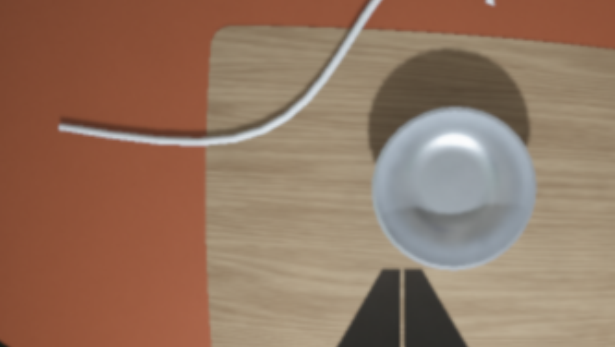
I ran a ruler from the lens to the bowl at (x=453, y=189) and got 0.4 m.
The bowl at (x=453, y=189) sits 0.4 m from the camera.
